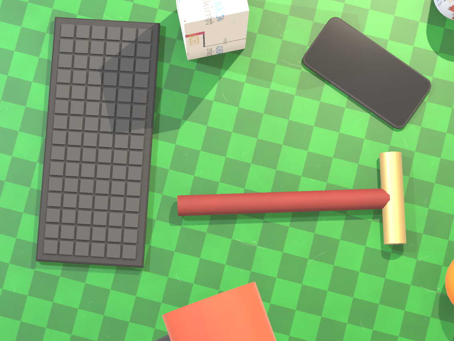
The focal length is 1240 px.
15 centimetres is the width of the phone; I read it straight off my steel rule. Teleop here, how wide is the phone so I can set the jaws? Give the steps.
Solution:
Physical span = 15.0 cm (from the question)
There's nothing to calculate: the width is 15.0 cm.
